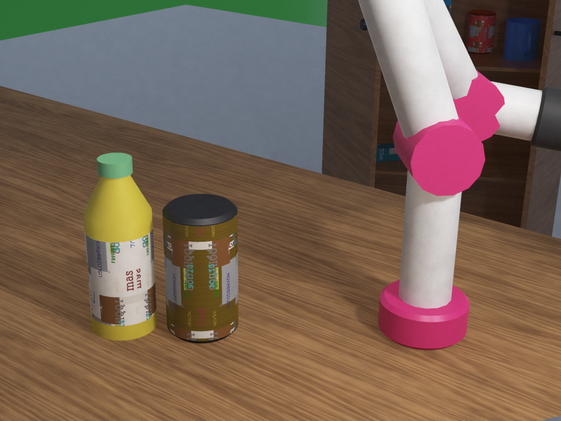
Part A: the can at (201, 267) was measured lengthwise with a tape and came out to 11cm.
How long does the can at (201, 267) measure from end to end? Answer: 11cm
